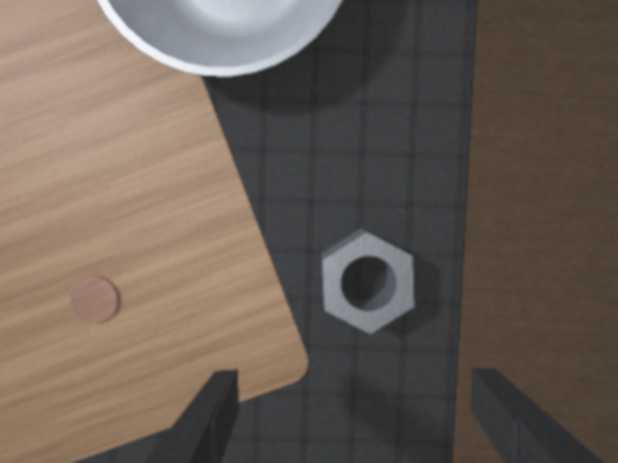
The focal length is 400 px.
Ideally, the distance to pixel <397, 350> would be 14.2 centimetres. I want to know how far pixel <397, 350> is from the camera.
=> roughly 19.8 centimetres
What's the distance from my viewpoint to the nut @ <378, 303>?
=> roughly 18.2 centimetres
